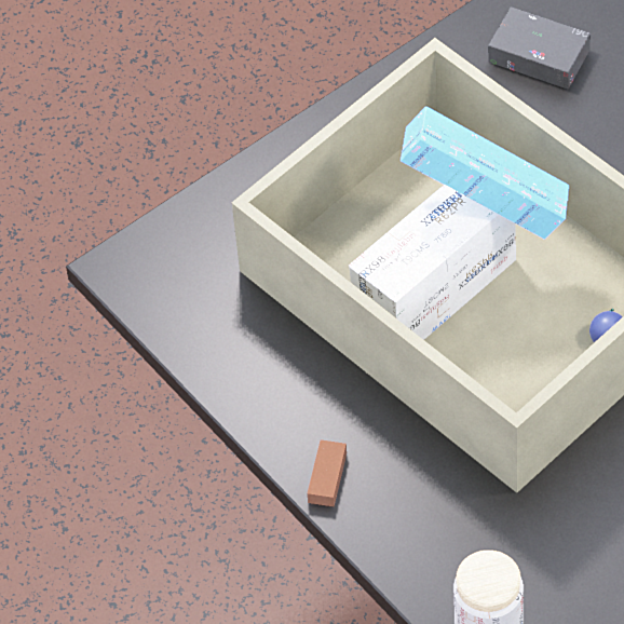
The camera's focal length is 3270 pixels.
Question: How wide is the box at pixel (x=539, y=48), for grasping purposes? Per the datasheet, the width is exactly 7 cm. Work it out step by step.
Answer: Physical size = 7.0 cm (from the question)
There's nothing to calculate: the width is 7.0 cm.
